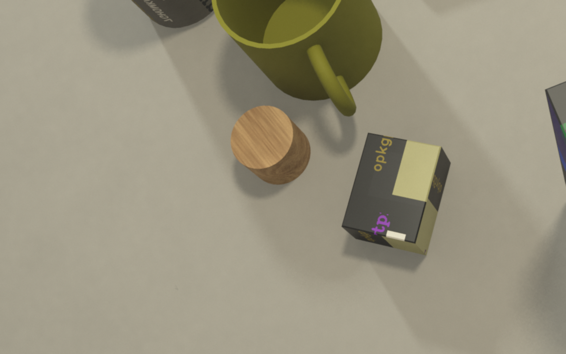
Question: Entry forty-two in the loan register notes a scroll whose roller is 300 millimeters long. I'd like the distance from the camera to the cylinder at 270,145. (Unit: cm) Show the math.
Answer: True size ~ 5.6 cm
Opposite edges: (241, 116), (299, 175)
Apparent size = sqrt((299 - 241)**2 + (175 - 116)**2) = 83 px
Focal length ~ 980 px
Distance from the camera = focal length * true size / apparent size = 980 * 5.6 / 83 = 66.1 cm
